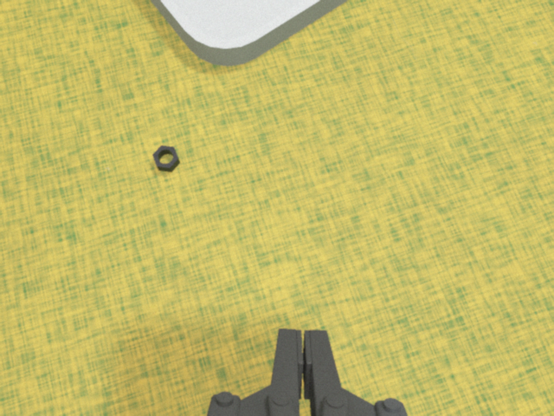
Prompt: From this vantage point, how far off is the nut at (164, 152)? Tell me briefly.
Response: The depth is 0.302 metres.

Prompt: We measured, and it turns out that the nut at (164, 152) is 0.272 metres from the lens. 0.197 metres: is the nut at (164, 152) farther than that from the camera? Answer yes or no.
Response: Yes

